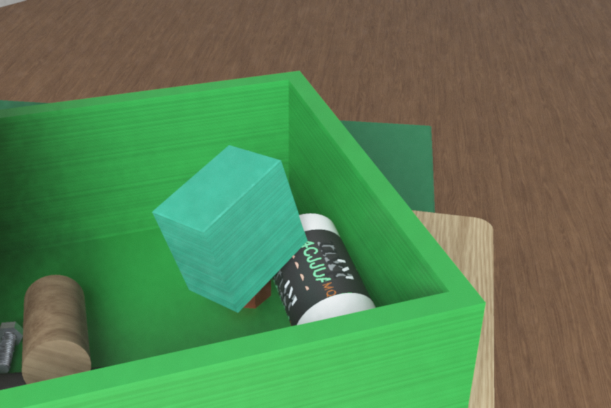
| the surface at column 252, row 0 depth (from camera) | 3.56 metres. |
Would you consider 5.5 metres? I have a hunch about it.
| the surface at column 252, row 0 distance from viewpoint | 3.56 metres. |
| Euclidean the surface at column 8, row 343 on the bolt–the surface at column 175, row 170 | 0.186 metres. |
